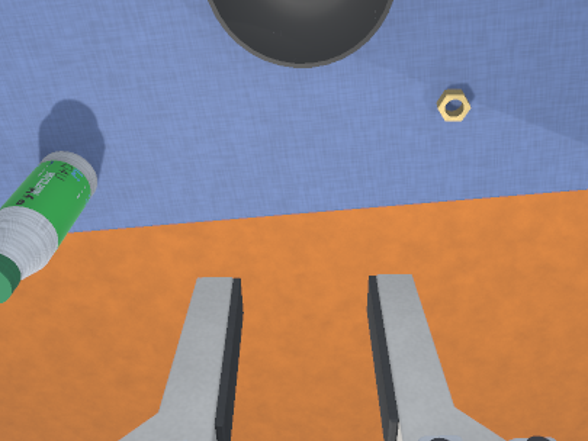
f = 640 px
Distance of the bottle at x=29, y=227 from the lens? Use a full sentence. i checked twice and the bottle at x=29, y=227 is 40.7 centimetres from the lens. The camera sees the bottle at x=29, y=227 at a depth of 40.7 centimetres.
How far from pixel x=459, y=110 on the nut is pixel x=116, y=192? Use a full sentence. The segment joining pixel x=459, y=110 on the nut and pixel x=116, y=192 has a length of 26.4 centimetres.
